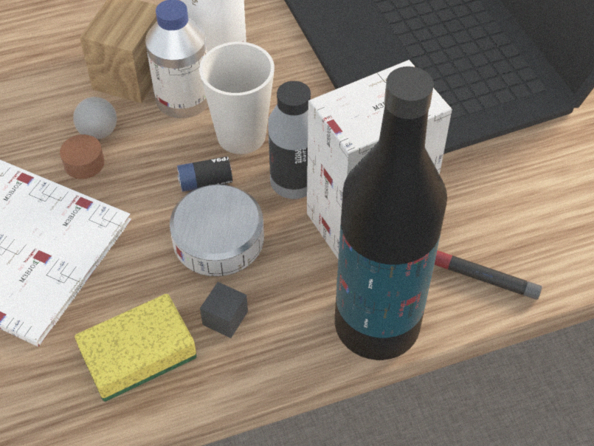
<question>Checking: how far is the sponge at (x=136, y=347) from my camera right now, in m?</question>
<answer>0.791 metres</answer>
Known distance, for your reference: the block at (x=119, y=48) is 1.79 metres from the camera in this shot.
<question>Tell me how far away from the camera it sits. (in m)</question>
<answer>1.79 metres</answer>
